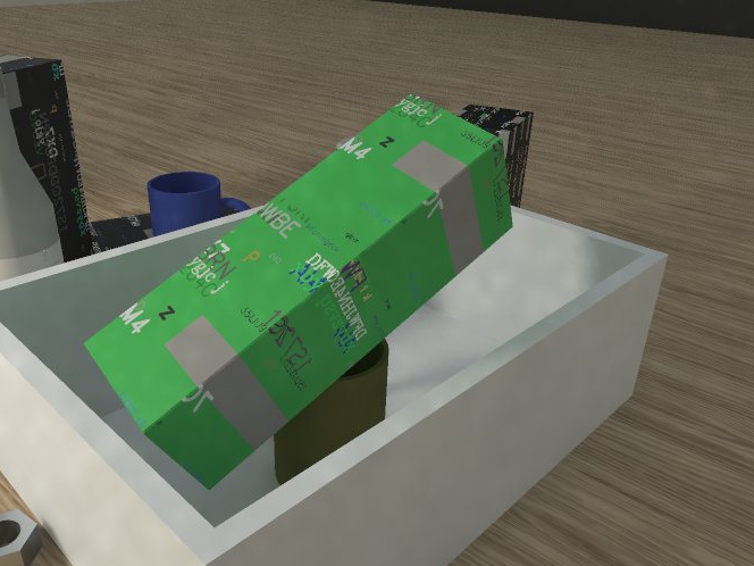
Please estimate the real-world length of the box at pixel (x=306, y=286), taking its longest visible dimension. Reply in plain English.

Around 22.1 centimeters, longest side.

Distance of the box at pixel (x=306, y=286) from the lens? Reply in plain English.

About 31.8 centimeters from the camera.

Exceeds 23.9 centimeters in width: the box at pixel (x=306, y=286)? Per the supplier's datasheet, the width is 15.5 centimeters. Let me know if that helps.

no

